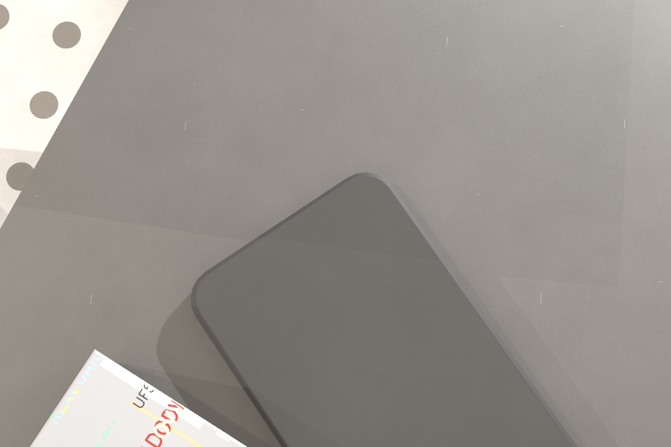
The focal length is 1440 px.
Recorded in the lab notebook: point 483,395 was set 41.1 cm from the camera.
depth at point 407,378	41.3 cm.
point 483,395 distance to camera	41.1 cm.
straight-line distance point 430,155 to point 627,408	9.4 cm.
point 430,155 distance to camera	43.4 cm.
